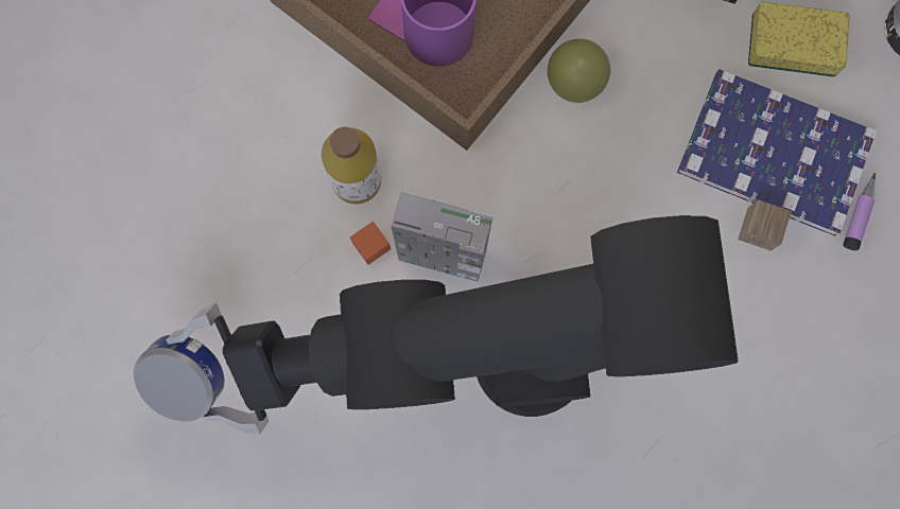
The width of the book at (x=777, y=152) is 5.1 in.
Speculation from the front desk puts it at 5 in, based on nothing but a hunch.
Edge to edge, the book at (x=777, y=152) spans 5.1 in.
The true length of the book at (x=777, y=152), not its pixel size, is 7.7 in.
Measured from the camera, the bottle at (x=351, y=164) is 42.9 in away.
